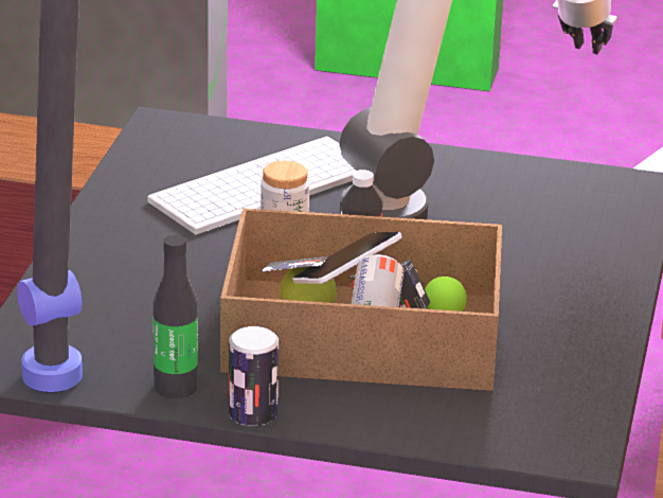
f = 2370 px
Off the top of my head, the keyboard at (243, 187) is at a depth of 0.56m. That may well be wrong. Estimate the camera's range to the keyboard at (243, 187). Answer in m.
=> 3.75m
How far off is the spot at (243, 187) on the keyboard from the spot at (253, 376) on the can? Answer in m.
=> 0.66m
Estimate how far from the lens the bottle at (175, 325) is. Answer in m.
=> 3.19m
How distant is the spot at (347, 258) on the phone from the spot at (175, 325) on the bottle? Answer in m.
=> 0.3m
